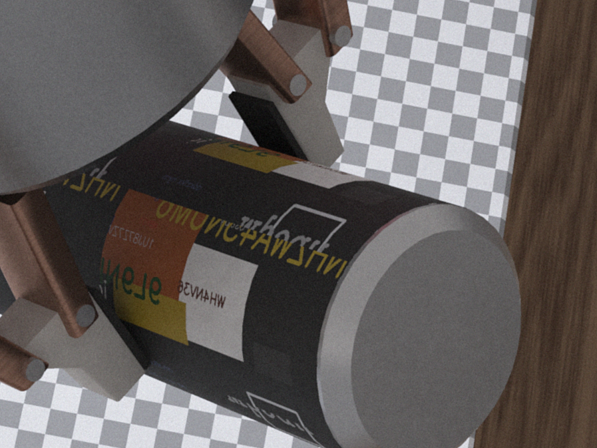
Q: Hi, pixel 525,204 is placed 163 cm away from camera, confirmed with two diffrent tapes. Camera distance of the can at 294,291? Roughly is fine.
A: 48 cm
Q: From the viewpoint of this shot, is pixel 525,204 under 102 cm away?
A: nope
